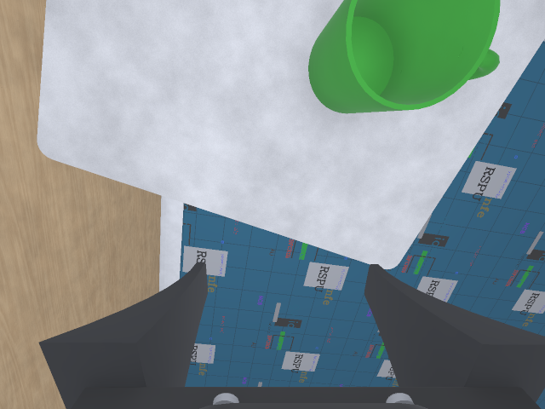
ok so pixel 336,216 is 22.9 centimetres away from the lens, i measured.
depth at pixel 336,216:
22.9 centimetres
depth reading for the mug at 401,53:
17.2 centimetres
